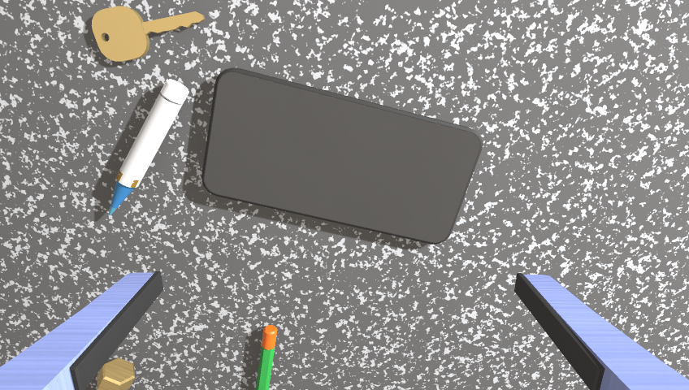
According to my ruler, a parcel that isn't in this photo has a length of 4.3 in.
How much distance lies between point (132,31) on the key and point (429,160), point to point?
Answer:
~6.5 in
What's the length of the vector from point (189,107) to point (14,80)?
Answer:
~3.5 in
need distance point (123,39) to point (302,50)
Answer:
~3.5 in
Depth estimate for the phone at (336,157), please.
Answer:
~8.5 in
